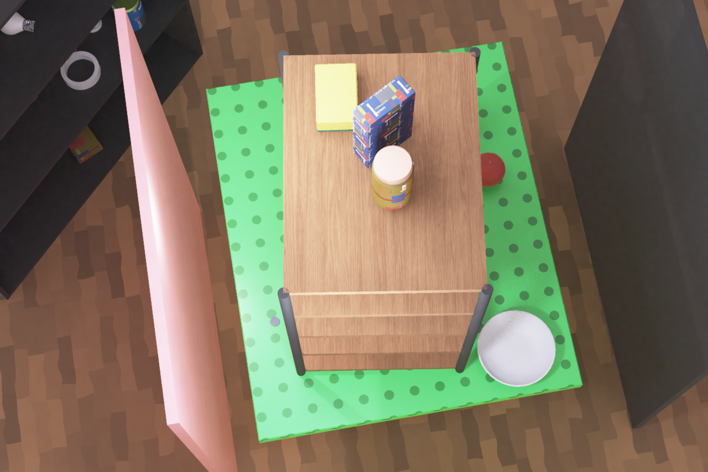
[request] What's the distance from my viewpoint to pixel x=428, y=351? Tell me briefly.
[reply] Depth: 2.35 m.
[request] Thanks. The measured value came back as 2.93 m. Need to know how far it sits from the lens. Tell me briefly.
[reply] The depth is 2.93 m.
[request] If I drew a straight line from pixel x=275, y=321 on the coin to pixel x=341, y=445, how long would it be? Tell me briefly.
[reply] Straight line: 0.97 m.
